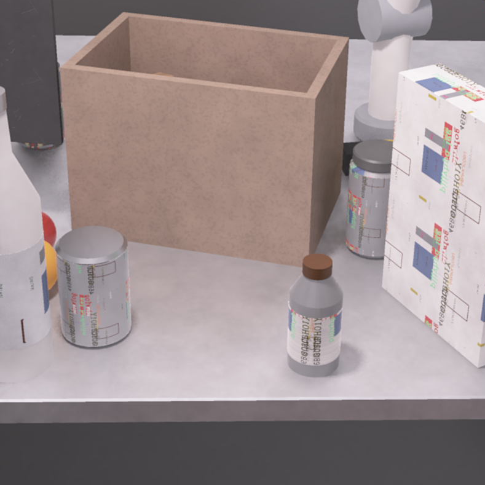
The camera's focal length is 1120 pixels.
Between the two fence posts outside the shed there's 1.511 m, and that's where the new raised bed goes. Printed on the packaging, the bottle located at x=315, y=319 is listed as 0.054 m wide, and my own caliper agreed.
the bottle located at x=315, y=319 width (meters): 0.054
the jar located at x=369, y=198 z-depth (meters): 1.321
